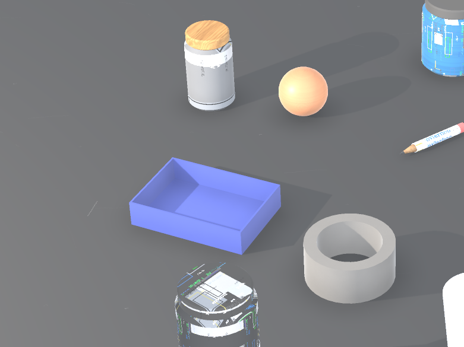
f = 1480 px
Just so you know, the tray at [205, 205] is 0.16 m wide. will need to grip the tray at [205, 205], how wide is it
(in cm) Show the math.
True size ≈ 16.0 cm, as given
There's nothing to calculate: the width is 16.0 cm.
